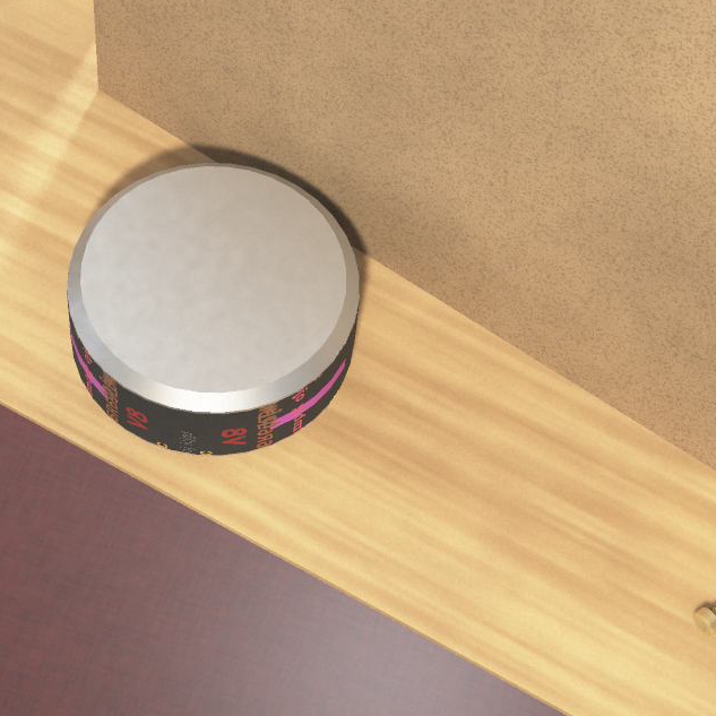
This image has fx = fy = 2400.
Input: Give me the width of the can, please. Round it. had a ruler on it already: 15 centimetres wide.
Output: 15 centimetres
